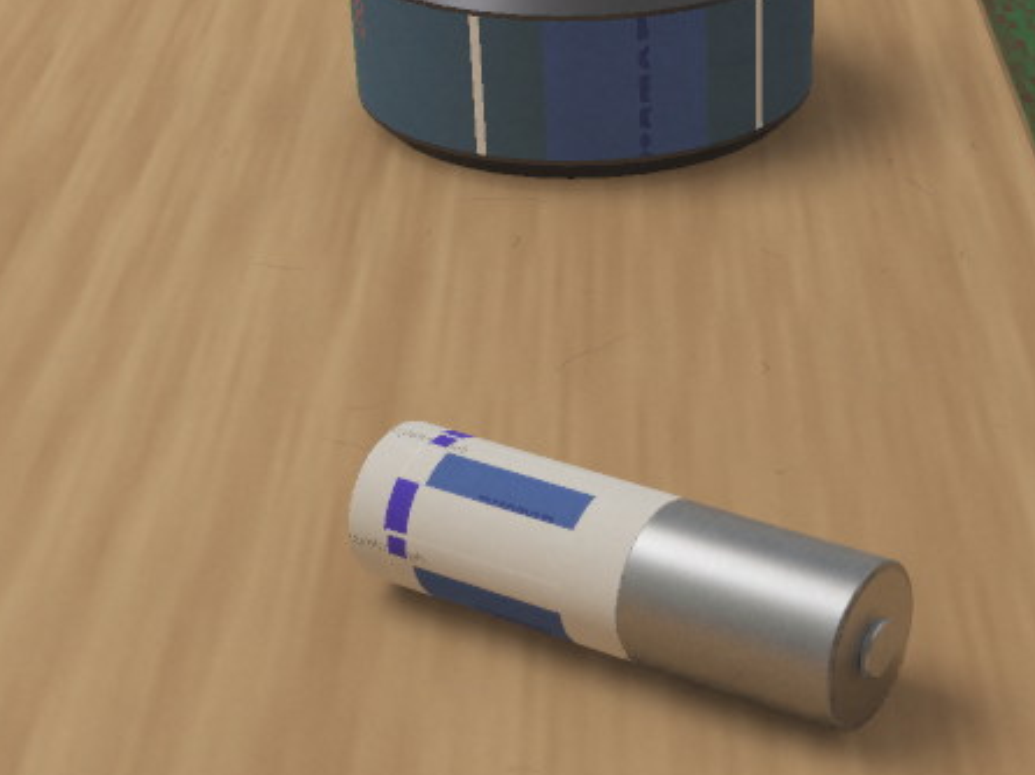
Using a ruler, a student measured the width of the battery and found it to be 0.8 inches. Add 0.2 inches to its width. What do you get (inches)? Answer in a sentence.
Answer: It works out to 1 inch.
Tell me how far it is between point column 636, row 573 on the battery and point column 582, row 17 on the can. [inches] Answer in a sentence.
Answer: The Euclidean distance from point column 636, row 573 on the battery to point column 582, row 17 on the can measures 6.5 inches.
